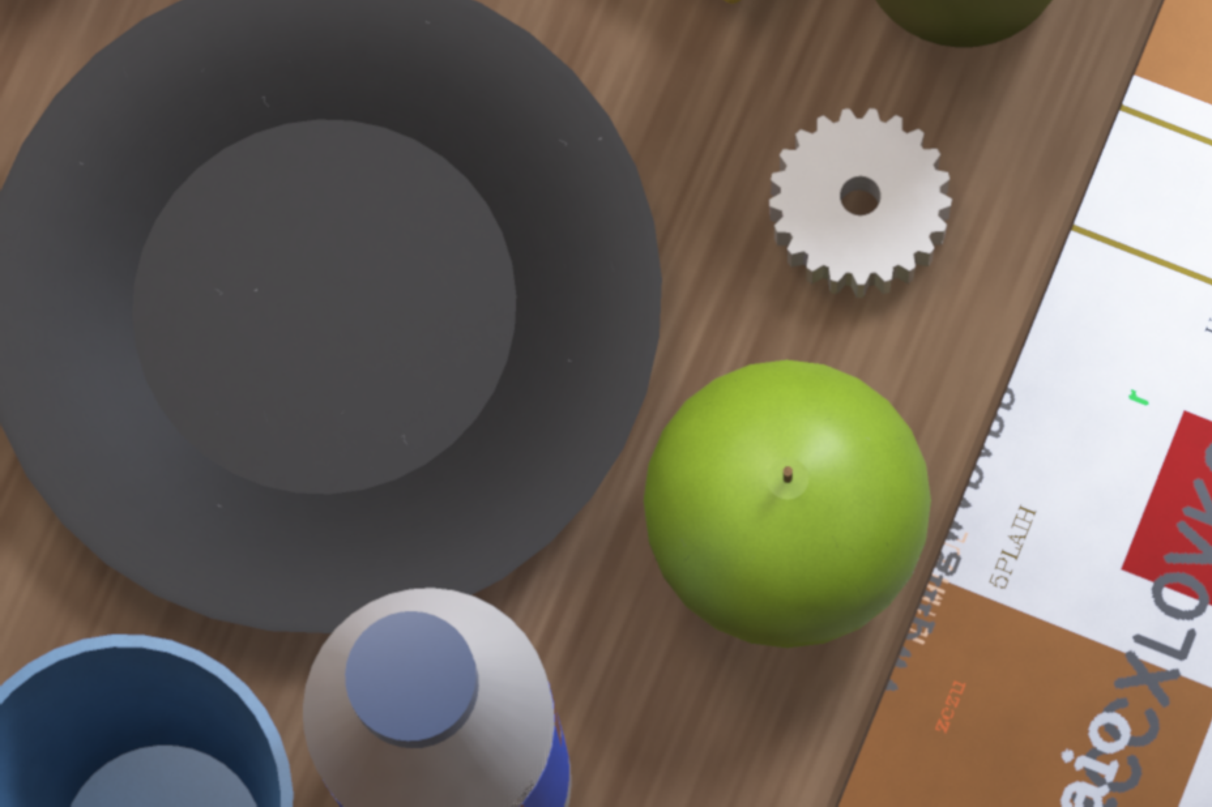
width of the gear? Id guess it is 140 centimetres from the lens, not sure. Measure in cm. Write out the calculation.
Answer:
Distance ≈ 132.4 cm
Edge pixels: (769, 203), (950, 203)
Span in the image = 950 - 769 = 181 px
Focal length ≈ 4920 px
True span = distance * span in the image / focal length = 132.4 * 181 / 4920 = 4.9 cm
